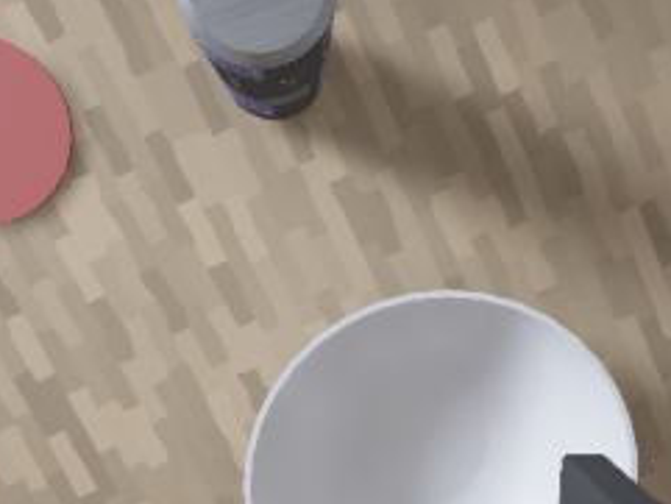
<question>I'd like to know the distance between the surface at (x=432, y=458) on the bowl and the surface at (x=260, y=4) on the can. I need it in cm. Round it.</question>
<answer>26 cm</answer>
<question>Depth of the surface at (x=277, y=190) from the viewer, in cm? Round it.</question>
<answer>36 cm</answer>
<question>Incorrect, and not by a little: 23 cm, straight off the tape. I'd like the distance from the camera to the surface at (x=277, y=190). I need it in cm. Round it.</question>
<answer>23 cm</answer>
